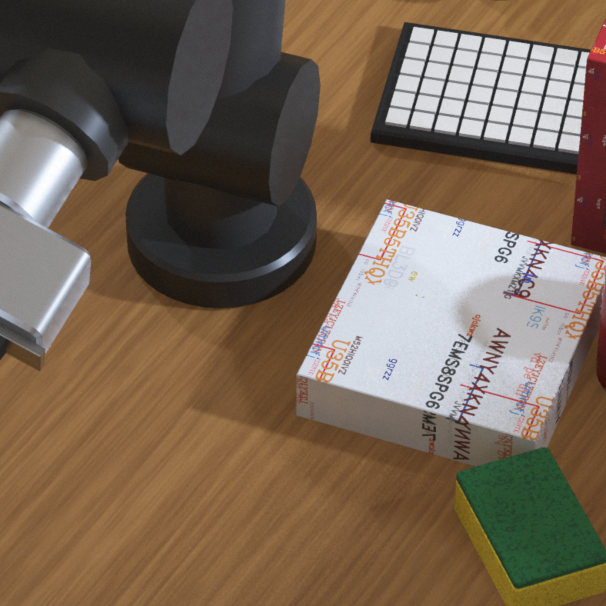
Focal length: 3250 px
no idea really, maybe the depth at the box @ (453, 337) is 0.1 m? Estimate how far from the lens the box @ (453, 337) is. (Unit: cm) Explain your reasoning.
True span: about 18.0 cm
Endpoints: (333, 303), (579, 372)
Apparent span = sqrt((579 - 333)^2 + (372 - 303)^2) = 255 px
Depth = focal length * true span / apparent span = 3250 * 18.0 / 255 = 229.4 cm
